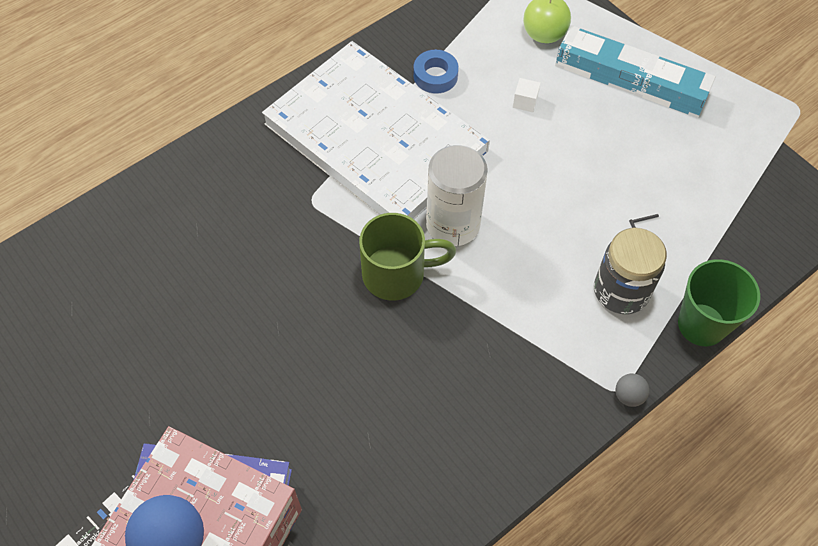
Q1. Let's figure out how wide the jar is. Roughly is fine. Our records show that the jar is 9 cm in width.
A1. 9 cm

